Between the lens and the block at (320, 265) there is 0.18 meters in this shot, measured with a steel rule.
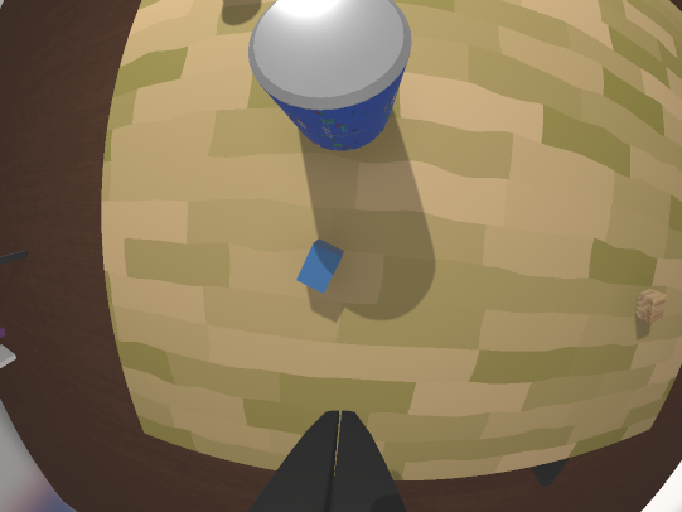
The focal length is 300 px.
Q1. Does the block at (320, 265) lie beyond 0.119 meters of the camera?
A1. Yes.

